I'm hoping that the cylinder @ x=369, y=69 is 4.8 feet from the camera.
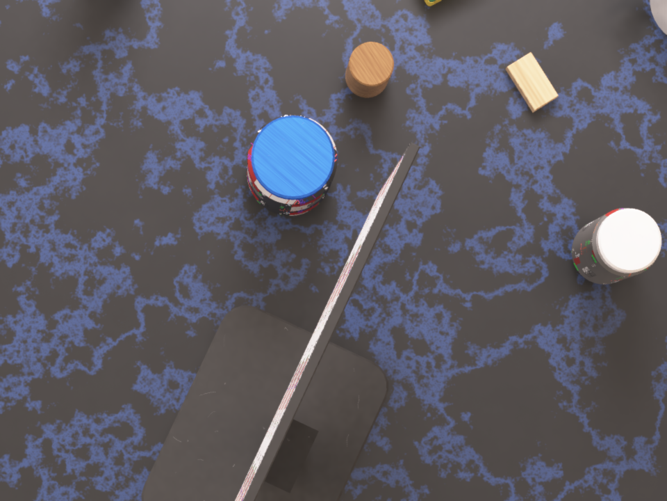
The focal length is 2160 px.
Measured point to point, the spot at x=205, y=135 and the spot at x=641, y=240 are 1.4 feet apart.
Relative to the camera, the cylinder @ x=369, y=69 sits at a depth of 6.5 feet.
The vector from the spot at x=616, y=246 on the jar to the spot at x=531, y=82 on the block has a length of 0.7 feet.
